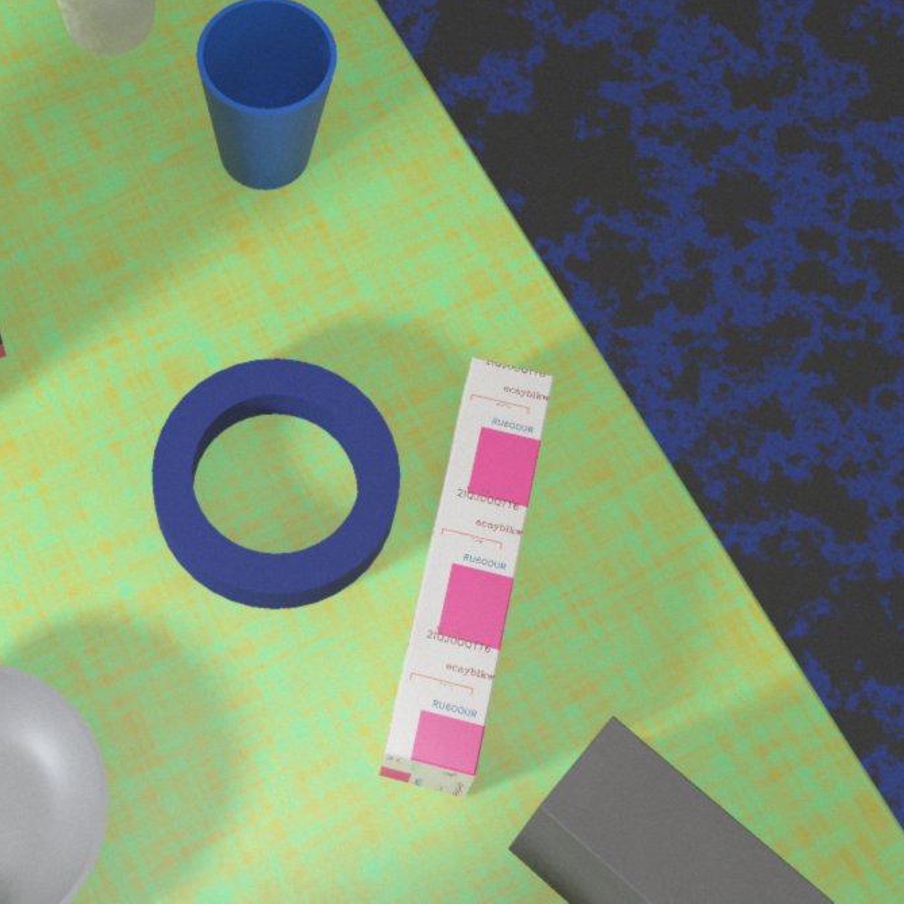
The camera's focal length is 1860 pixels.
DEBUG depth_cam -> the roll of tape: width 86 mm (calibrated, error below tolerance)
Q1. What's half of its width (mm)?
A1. 43

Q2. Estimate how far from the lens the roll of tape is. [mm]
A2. 667

